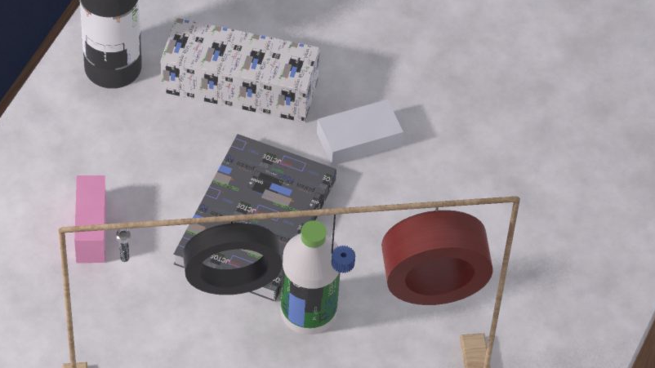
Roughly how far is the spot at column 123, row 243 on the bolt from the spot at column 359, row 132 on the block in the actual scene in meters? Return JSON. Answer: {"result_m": 0.63}
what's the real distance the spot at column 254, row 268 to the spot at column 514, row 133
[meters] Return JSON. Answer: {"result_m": 0.64}
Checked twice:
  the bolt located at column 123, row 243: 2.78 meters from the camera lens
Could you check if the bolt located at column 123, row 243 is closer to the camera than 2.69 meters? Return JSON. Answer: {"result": false}
